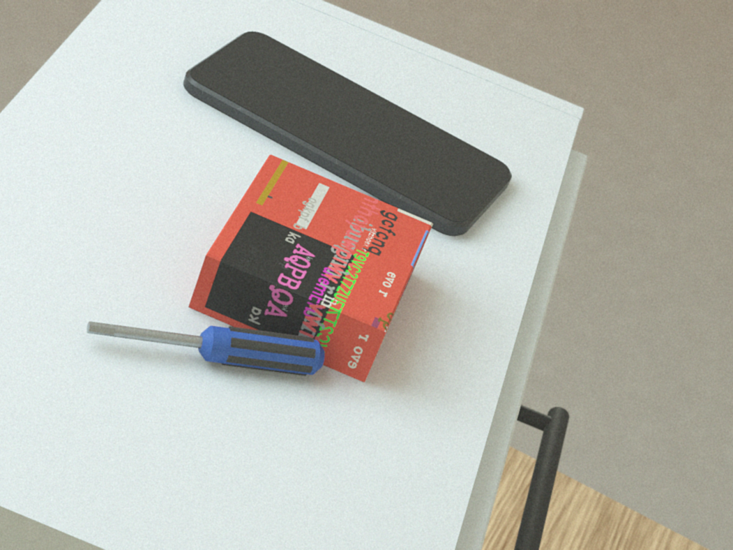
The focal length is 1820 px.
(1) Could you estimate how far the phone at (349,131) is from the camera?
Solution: The phone at (349,131) sits about 86.3 cm away.
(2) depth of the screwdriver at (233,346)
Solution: Maybe 70.1 cm.
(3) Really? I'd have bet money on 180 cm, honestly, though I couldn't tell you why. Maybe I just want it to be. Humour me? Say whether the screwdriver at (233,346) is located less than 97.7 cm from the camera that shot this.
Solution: Yes.
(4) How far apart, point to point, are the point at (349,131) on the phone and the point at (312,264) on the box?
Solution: About 14.7 cm apart.
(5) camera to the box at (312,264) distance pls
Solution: It's 73.2 cm away.
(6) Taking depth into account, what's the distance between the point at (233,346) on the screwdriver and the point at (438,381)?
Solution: Straight line: 9.3 cm.
